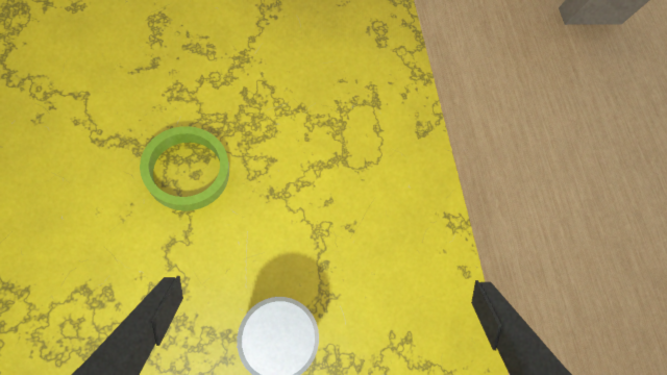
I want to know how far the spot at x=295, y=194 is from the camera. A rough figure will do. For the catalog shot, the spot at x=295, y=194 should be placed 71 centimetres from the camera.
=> 51 centimetres
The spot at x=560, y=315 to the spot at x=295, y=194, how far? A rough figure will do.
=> 131 centimetres
